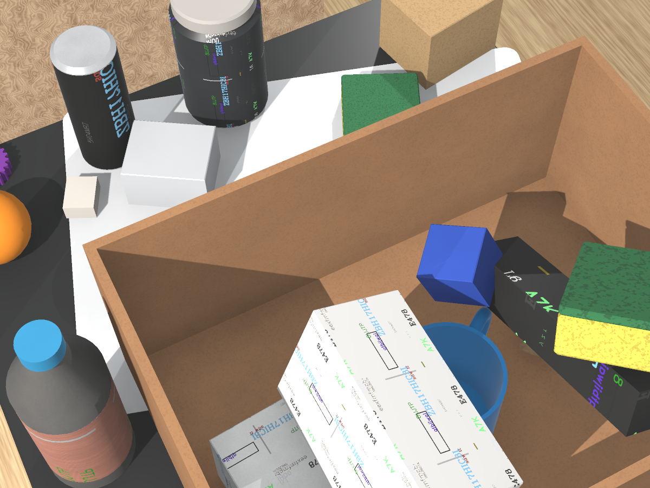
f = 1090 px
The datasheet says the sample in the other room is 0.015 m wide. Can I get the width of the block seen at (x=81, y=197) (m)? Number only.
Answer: 0.029
